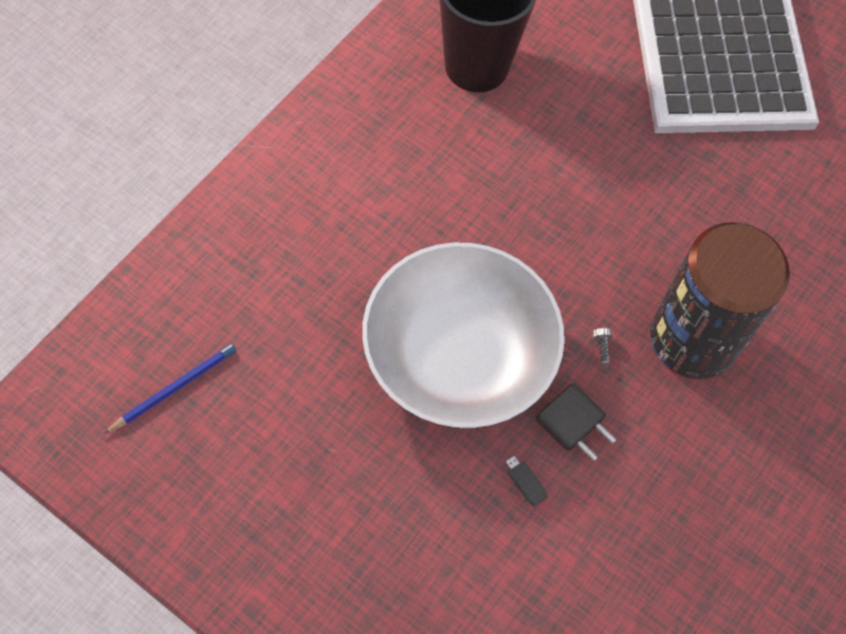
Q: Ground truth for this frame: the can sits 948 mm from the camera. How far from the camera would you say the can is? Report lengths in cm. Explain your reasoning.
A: Distance ~ 94.8 cm (from the question)
There's nothing to calculate: the depth is 94.8 cm.
